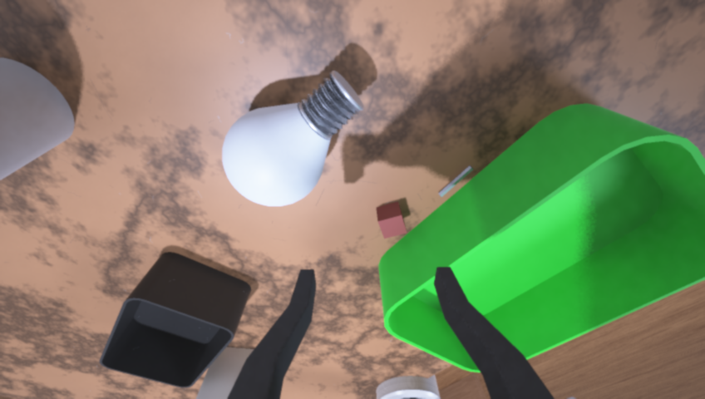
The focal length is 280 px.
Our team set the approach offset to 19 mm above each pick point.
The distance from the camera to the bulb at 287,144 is 142 mm.
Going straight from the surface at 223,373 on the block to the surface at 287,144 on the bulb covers 308 mm.
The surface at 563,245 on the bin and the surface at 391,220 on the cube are 162 mm apart.
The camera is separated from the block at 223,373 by 317 mm.
